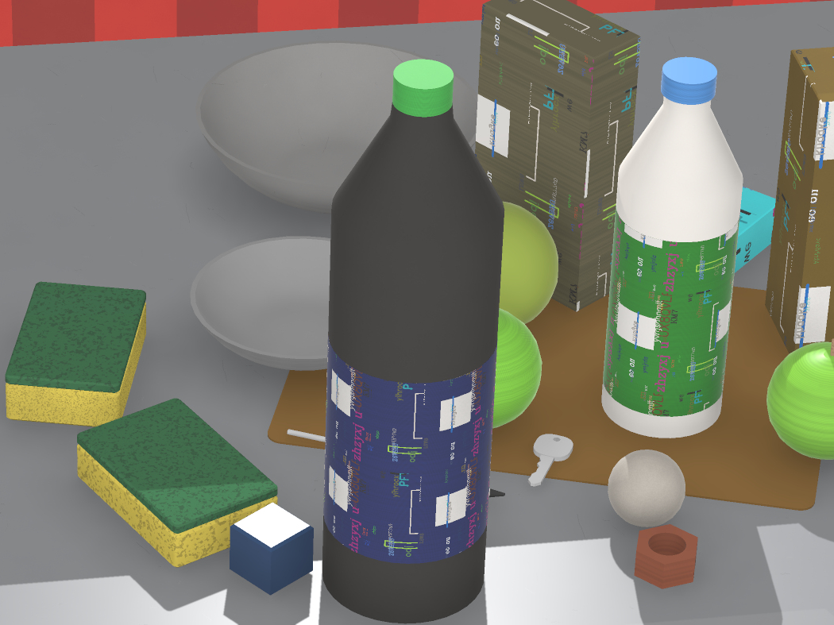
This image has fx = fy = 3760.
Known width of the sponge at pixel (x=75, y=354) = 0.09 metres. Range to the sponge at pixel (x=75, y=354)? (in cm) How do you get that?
Actual size = 9.0 cm, as given
Edges: (14, 349), (138, 360)
Size in the image = √((138 - 14)² + (360 - 349)²) = 124 px
Distance = focal length · actual size / size in the image = 3760 · 9.0 / 124 = 272.9 cm
